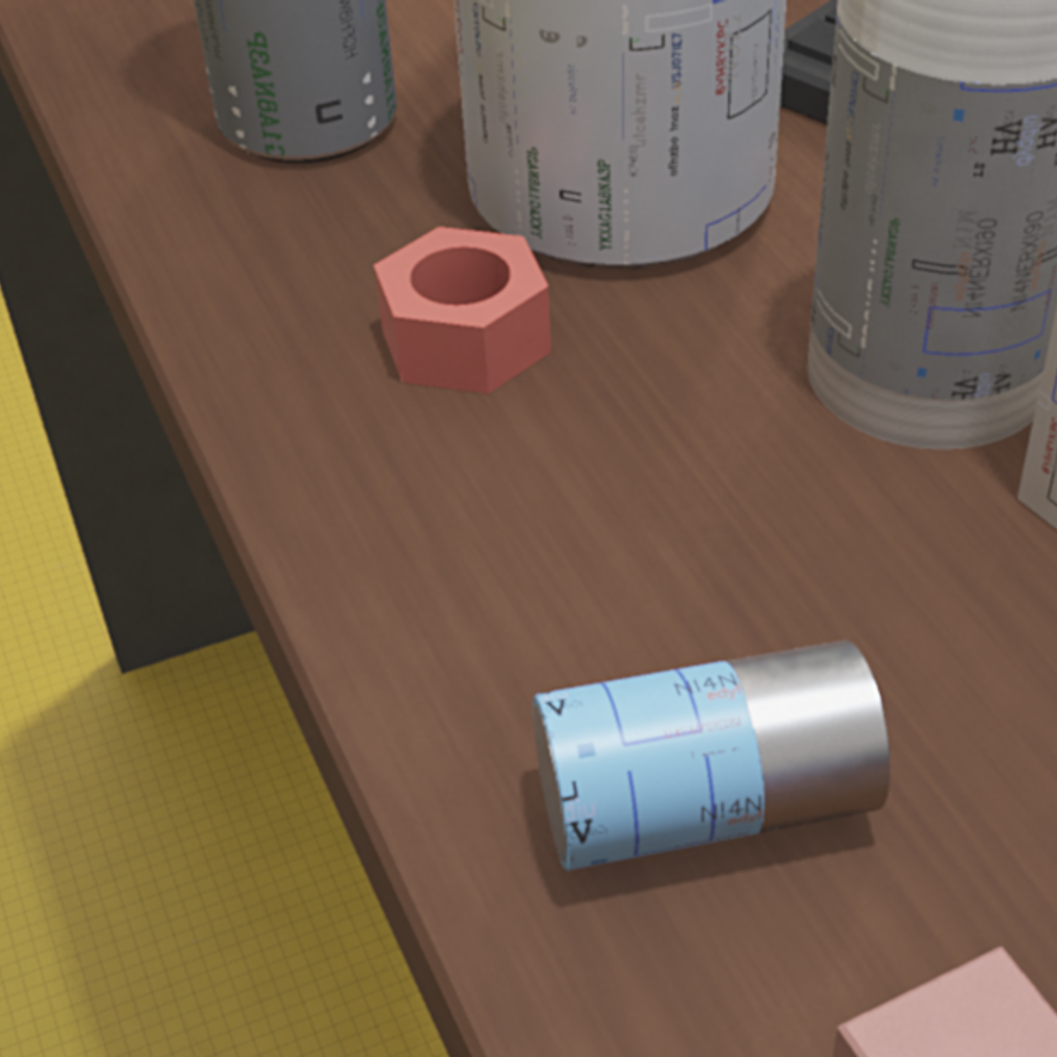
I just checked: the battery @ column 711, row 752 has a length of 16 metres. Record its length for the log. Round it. I think there's been a mix-up: it looks like 0.06 metres, not 16 metres.
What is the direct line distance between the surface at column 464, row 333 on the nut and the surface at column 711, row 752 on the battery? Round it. Around 0.15 metres, point to point.
